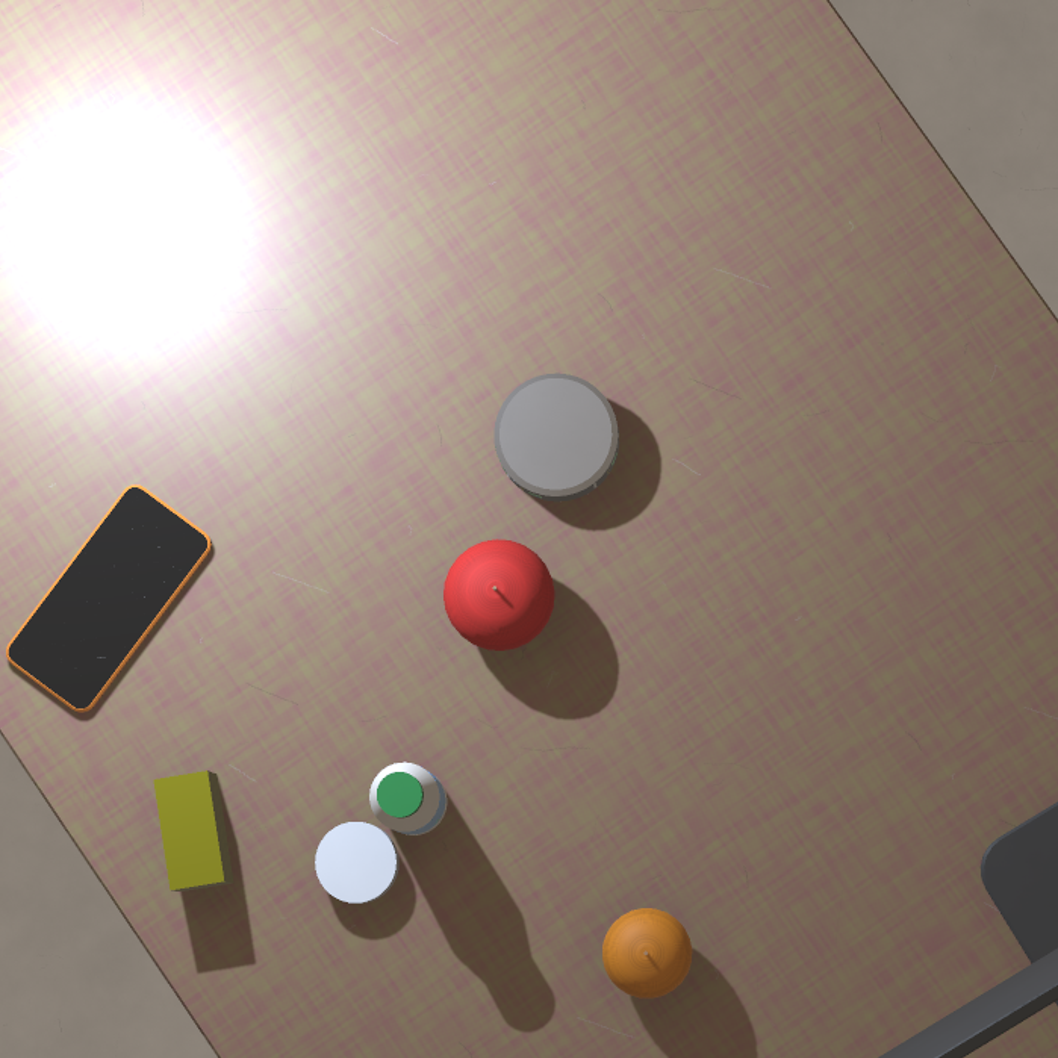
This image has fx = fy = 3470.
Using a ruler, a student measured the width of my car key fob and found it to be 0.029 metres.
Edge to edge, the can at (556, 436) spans 0.08 metres.
